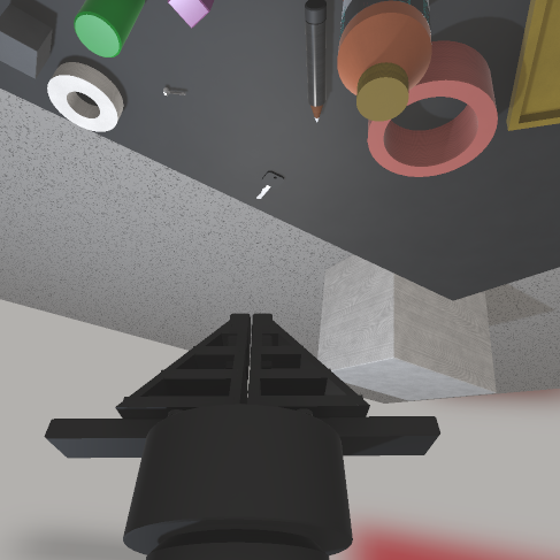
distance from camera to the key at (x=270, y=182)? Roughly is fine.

48 cm

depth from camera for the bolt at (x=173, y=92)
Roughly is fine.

38 cm

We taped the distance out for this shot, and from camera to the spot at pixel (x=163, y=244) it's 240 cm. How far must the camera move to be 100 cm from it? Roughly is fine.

140 cm

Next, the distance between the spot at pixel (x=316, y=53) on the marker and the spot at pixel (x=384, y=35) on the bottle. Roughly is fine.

11 cm

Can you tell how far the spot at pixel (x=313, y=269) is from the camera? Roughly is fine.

243 cm

